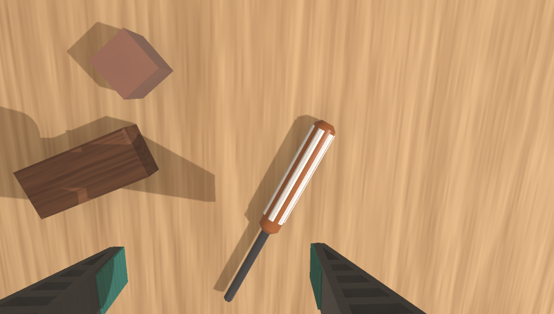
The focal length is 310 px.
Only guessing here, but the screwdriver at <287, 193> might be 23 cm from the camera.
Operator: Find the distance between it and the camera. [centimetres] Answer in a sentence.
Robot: The screwdriver at <287, 193> has a depth from the camera of 18.7 cm.
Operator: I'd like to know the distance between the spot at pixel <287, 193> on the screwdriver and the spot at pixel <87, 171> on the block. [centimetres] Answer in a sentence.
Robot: The distance from the spot at pixel <287, 193> on the screwdriver to the spot at pixel <87, 171> on the block is 11.7 cm.
